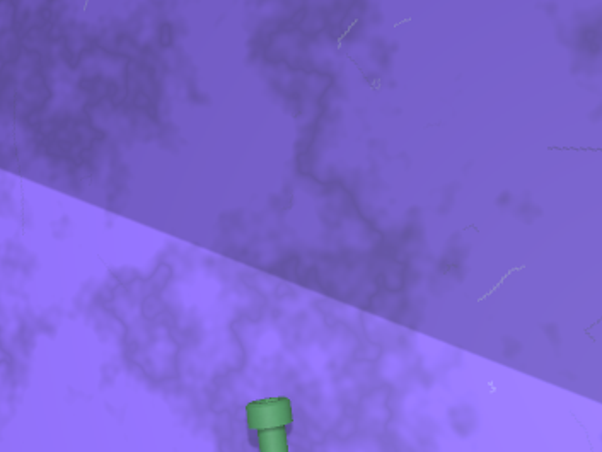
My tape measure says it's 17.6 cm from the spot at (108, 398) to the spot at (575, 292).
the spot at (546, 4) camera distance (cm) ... 30.9
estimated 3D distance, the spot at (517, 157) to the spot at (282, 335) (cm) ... 10.3
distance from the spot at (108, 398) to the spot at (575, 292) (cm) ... 17.6
